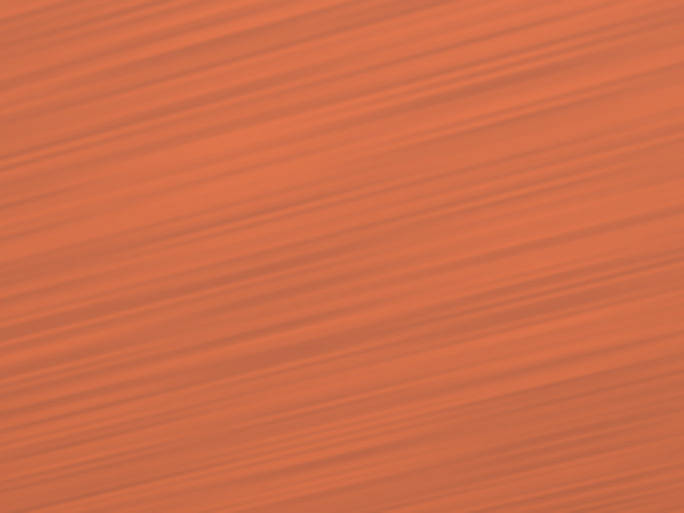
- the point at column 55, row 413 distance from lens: 2.9 inches
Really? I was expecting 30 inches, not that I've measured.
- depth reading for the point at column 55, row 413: 2.9 inches
